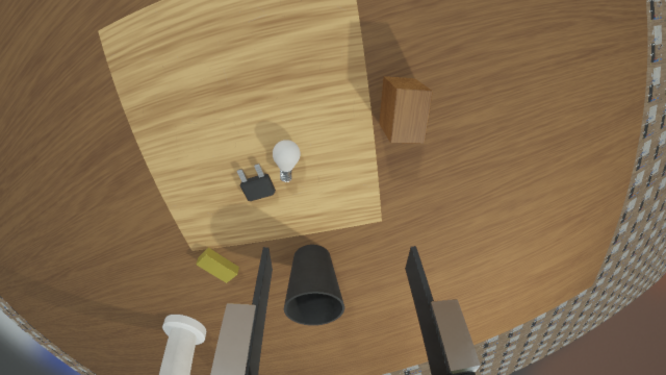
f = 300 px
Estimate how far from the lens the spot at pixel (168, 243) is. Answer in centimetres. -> 40.1 centimeters
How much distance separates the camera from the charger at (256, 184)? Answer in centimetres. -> 34.2 centimeters
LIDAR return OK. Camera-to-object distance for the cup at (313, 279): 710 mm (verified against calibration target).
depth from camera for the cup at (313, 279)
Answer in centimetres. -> 71 centimeters
